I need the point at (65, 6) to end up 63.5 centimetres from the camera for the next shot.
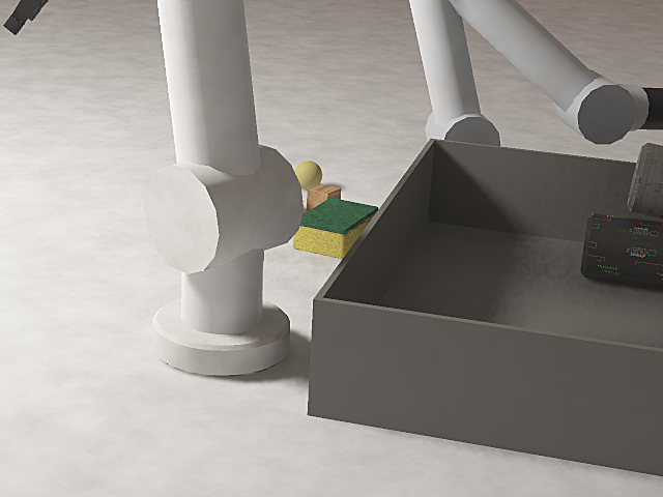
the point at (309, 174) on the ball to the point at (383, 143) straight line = 31.9 centimetres.
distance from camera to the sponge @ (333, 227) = 155.7 centimetres.
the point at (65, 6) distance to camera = 314.1 centimetres.
